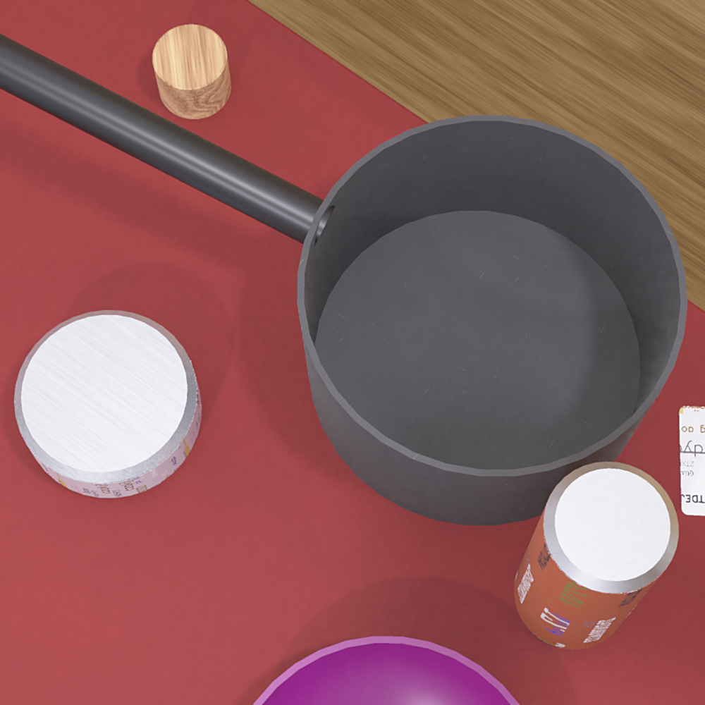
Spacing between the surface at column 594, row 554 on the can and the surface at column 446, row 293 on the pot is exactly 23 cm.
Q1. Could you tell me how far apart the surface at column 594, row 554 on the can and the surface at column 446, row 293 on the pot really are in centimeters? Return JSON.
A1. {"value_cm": 23}

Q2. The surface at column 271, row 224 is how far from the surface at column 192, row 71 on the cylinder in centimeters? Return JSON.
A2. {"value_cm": 14}

